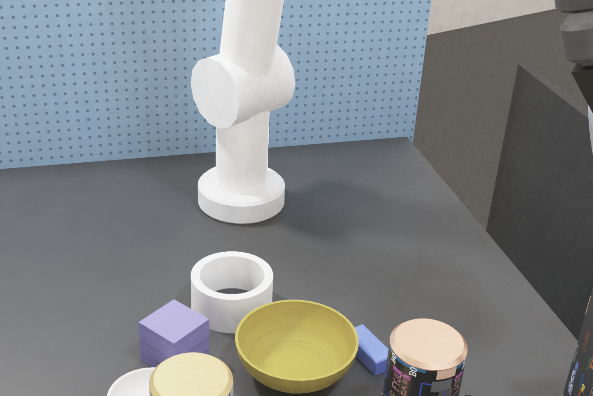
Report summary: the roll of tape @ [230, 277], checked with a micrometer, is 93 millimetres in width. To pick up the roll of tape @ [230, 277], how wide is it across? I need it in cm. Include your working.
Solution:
Real size = 9.3 cm, as given
Answer: 9.3 cm
